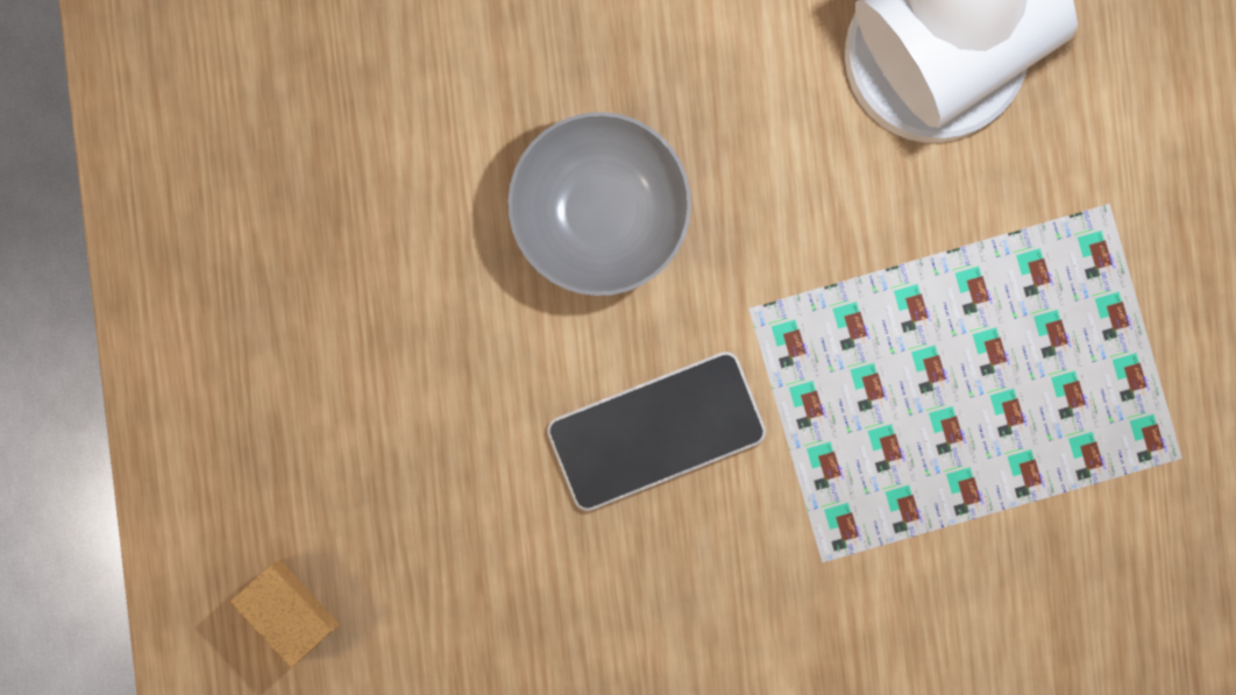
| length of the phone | 0.16m |
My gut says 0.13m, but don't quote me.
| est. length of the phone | 0.16m |
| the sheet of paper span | 0.3m |
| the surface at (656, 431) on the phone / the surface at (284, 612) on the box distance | 0.32m |
